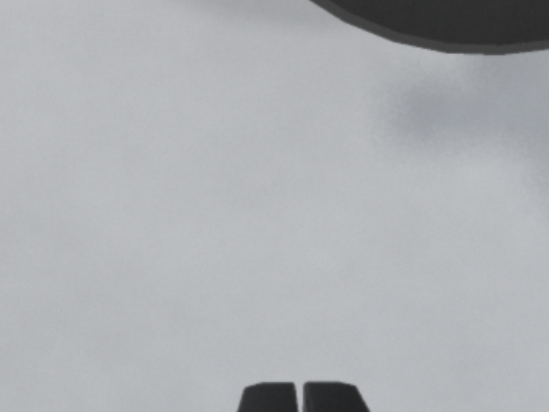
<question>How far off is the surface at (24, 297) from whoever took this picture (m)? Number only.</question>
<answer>0.371</answer>
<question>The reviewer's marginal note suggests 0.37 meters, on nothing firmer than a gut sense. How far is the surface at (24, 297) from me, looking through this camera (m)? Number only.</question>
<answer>0.371</answer>
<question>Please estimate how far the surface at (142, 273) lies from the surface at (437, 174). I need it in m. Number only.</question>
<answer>0.121</answer>
